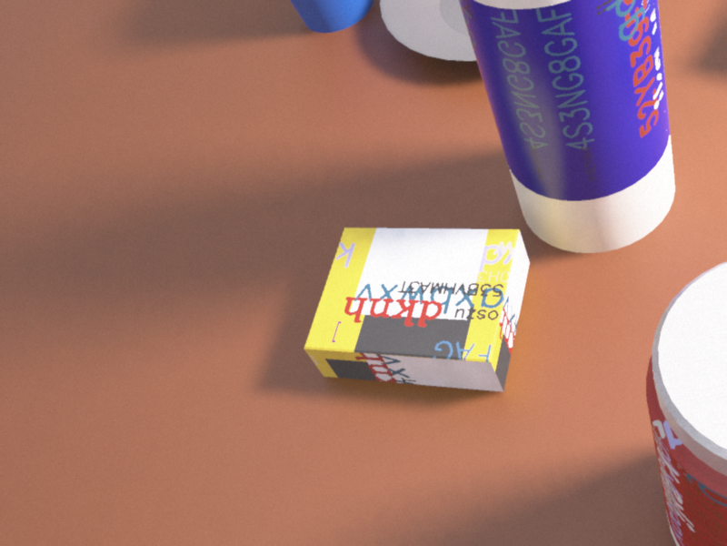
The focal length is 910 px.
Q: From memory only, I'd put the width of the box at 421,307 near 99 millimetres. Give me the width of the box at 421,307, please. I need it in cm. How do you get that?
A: Distance from the camera ≈ 43.3 cm
Edge pixels: (322, 294), (519, 311)
Size in pixels = √((519 - 322)² + (311 - 294)²) = 198 px
Actual size = distance from the camera × size in pixels / focal length = 43.3 × 198 / 910 = 9.4 cm
